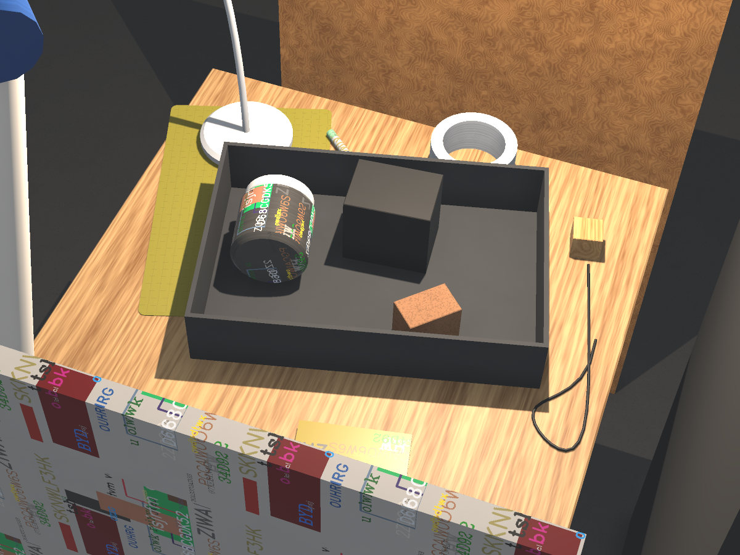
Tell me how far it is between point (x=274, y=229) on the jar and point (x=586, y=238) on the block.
about 0.36m
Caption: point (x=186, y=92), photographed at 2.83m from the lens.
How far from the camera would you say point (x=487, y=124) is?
about 1.6m
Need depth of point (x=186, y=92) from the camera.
2.83m
